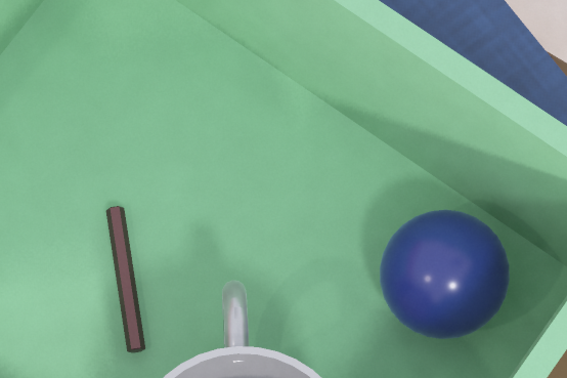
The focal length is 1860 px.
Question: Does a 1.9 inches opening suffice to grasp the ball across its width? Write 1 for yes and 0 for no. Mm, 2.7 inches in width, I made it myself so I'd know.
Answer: 0

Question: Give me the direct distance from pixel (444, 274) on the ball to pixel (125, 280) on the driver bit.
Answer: 7.2 inches.

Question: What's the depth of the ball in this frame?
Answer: 38.4 inches.

